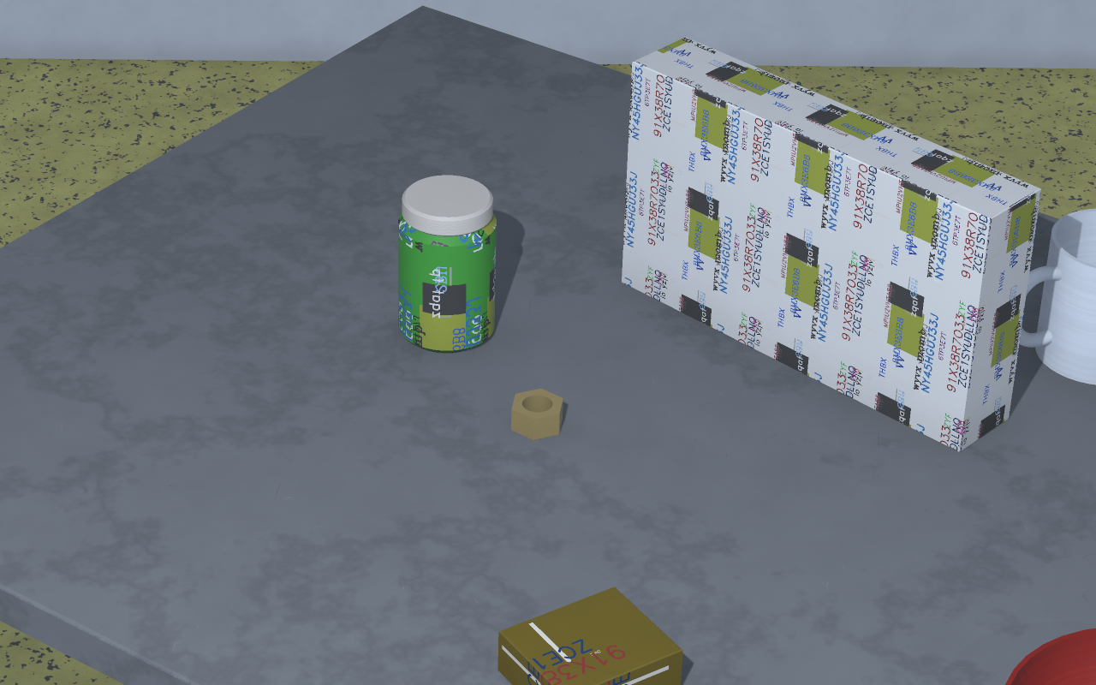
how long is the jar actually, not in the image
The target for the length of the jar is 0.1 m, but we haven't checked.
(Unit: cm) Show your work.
Distance ≈ 187.5 cm
Edge pixels: (447, 175), (447, 353)
Size in pixels = 353 − 175 = 178 px
Focal length ≈ 2730 px
Real size = distance × size in pixels ÷ focal length = 187.5 × 178 ÷ 2730 = 12.2 cm
